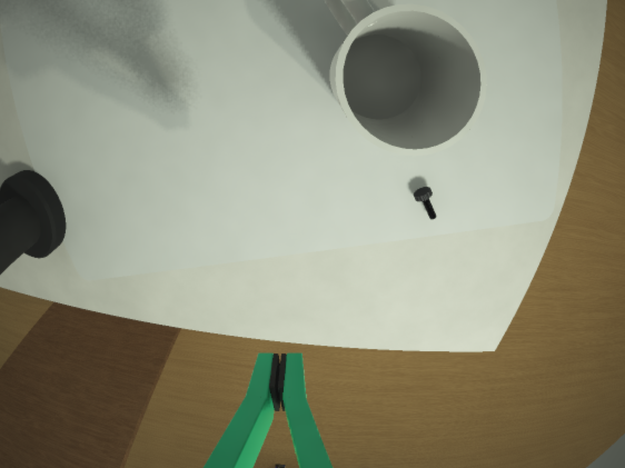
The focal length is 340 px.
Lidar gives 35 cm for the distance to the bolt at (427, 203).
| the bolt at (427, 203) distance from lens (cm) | 35 |
